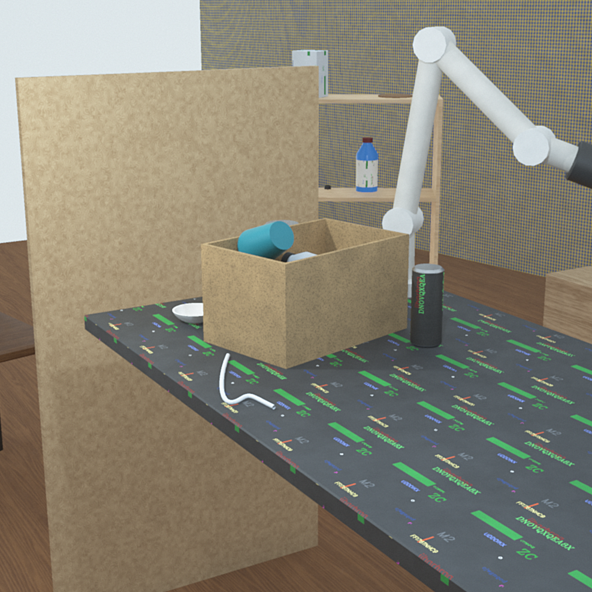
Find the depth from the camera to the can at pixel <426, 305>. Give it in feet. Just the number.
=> 5.7
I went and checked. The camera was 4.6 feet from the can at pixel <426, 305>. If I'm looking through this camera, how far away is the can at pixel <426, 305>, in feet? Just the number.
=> 4.6
